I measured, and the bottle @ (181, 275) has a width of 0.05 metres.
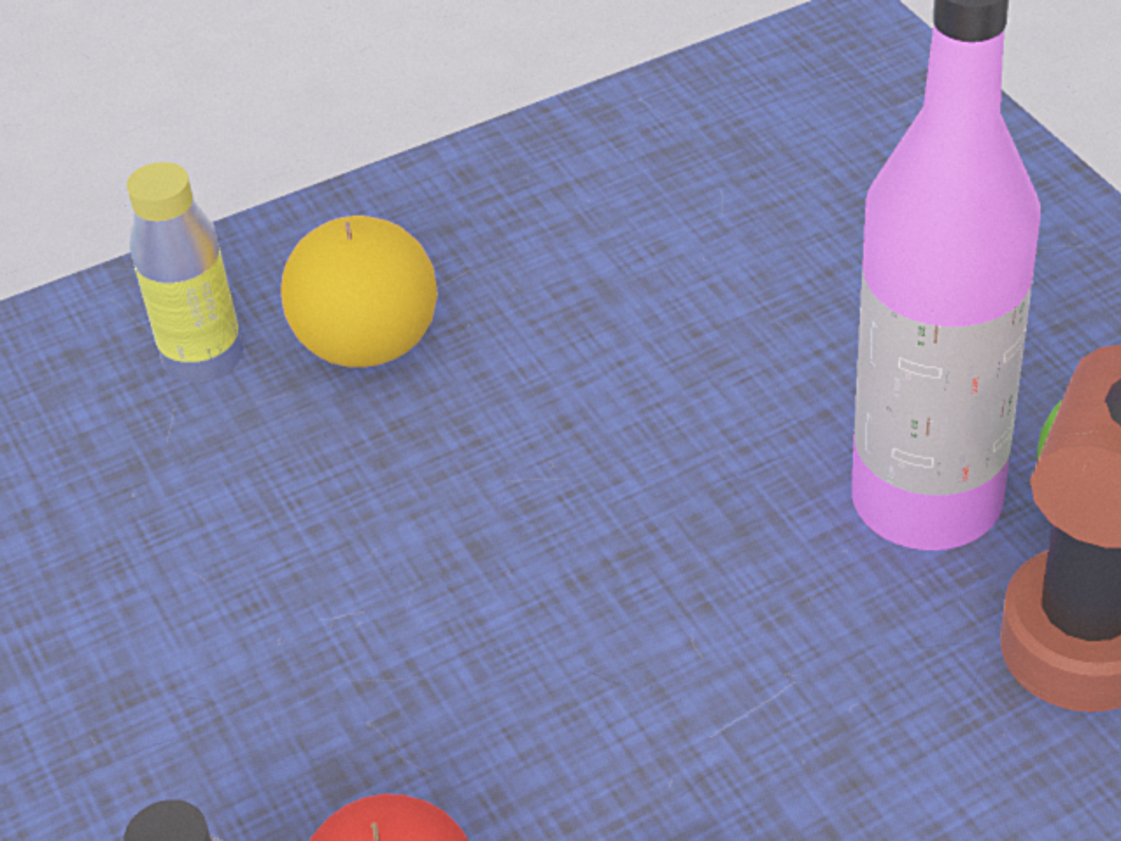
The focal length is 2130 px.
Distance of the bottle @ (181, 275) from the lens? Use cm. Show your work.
Actual size = 5.0 cm (from the question)
Endpoints: (139, 281), (221, 261)
Apparent size = sqrt((221 - 139)^2 + (281 - 261)^2) = 84 px
Distance = focal length * actual size / apparent size = 2130 * 5.0 / 84 = 126.8 cm
